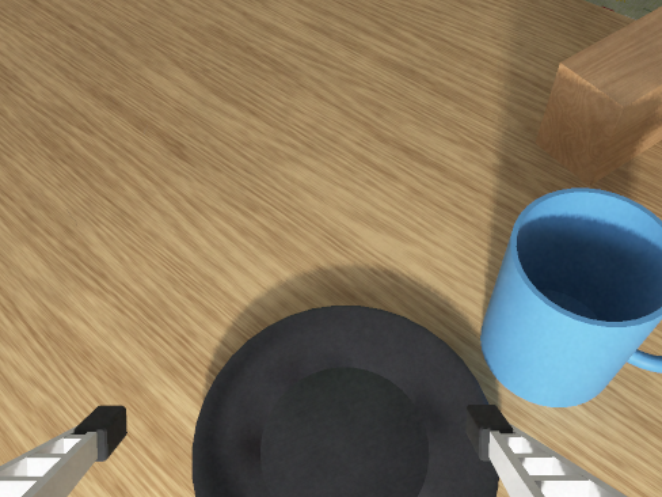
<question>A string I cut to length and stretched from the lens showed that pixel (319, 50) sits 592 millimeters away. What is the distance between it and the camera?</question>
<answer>You said it's 592 millimeters.</answer>
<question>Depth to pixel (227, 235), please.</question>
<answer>The camera is 474 millimeters from pixel (227, 235).</answer>
